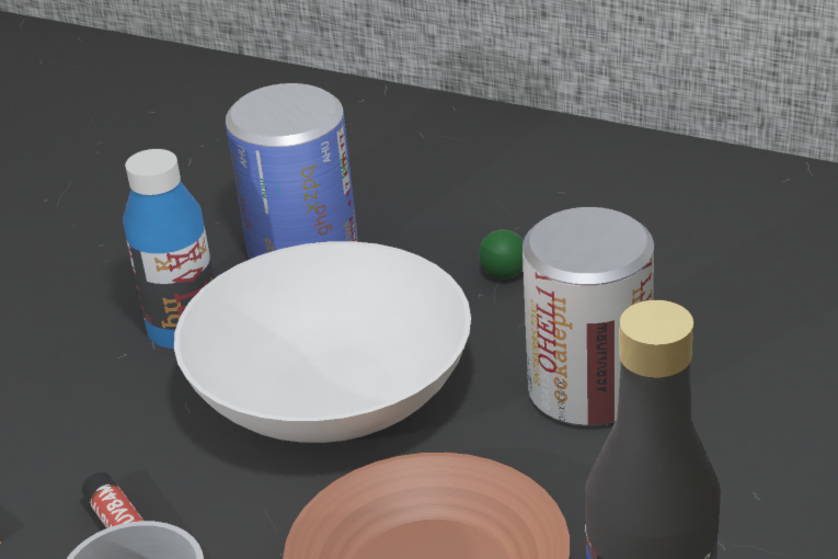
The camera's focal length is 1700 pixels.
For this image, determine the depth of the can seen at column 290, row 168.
about 105.6 centimetres
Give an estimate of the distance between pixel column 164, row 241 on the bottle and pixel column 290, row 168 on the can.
about 9.5 centimetres
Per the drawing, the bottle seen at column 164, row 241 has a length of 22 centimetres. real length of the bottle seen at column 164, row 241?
22 centimetres
